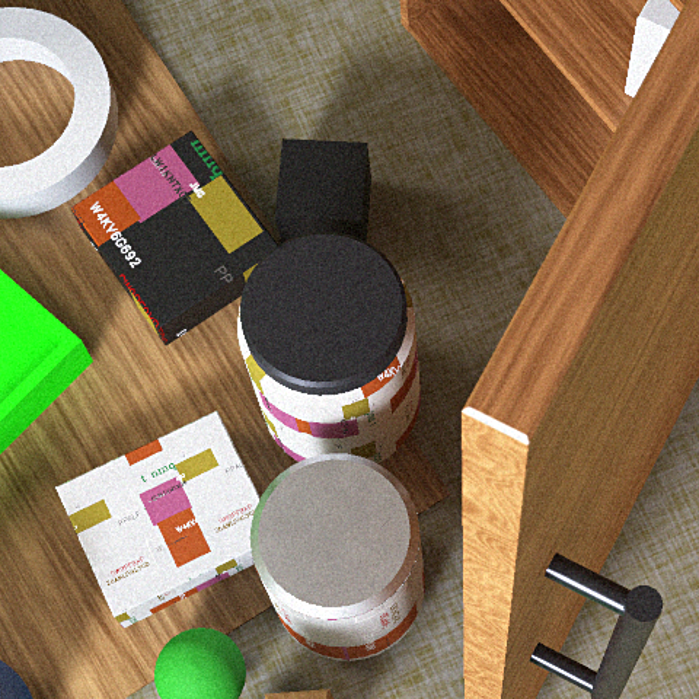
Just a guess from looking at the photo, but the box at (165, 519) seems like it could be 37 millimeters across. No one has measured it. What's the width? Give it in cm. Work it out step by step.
Depth ≈ 88.7 cm
Opposite edges: (88, 558), (251, 480)
Size in the image = sqrt((251 - 88)^2 + (558 - 480)^2) = 181 px
Focal length ≈ 1840 px
Real size = depth * size in the image / focal length = 88.7 * 181 / 1840 = 8.7 cm
